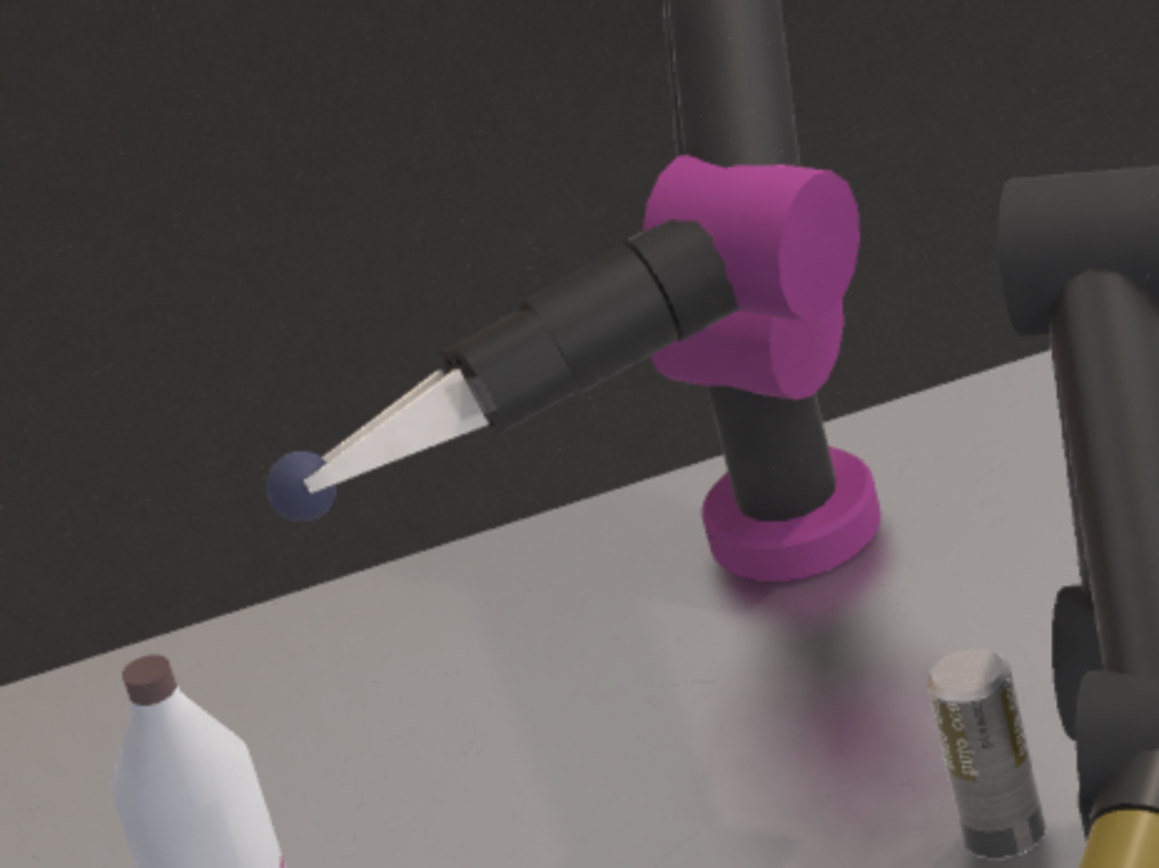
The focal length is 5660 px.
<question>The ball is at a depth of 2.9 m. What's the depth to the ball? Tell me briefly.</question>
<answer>According to the information above, 2.9 m.</answer>
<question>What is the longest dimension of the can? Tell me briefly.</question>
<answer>0.12 m.</answer>
